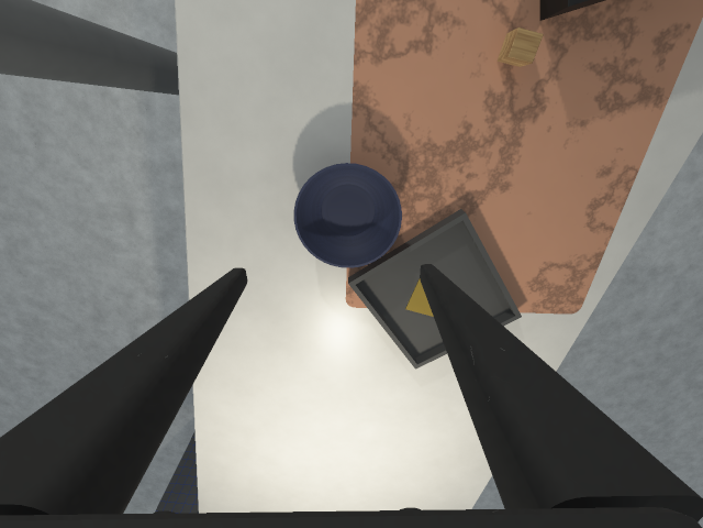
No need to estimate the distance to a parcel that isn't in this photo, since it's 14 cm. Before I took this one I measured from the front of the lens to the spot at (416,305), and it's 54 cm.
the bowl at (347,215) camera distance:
47.2 cm
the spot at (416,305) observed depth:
54 cm
